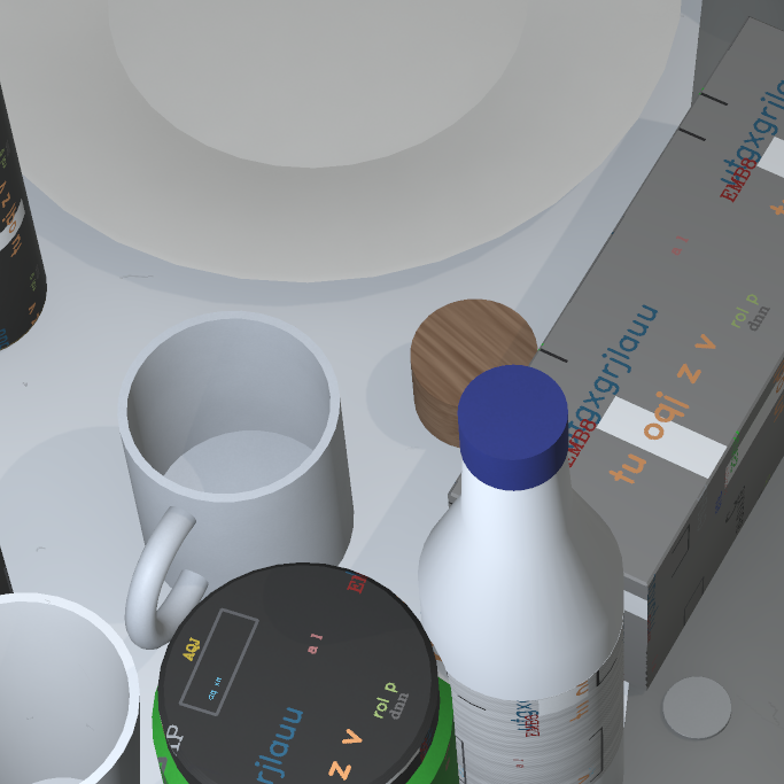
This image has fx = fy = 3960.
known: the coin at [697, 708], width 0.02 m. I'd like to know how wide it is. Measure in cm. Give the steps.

Real span = 2.0 cm (as stated)
No estimate is needed, so the answer is 2.0 cm.
